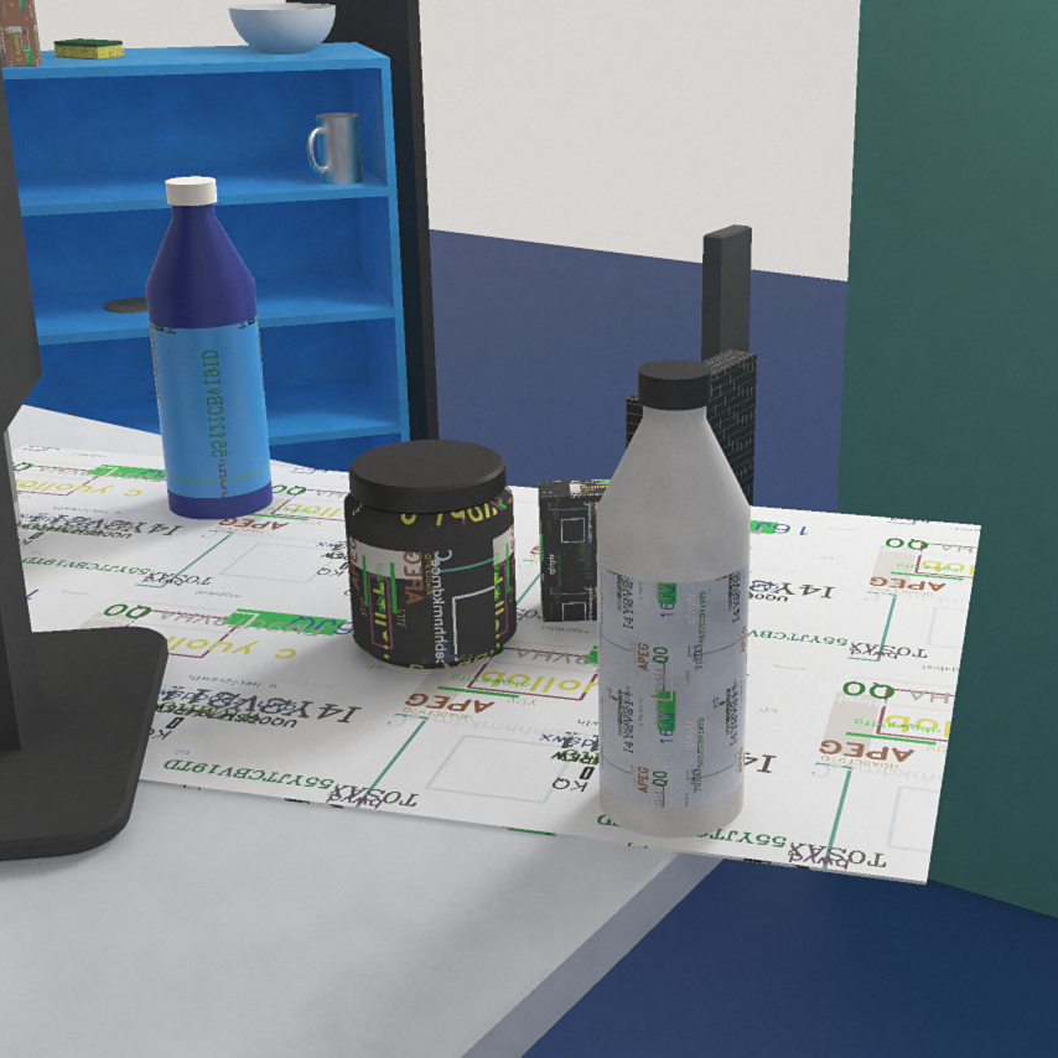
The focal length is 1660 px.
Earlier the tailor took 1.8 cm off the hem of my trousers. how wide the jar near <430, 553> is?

8.6 cm.

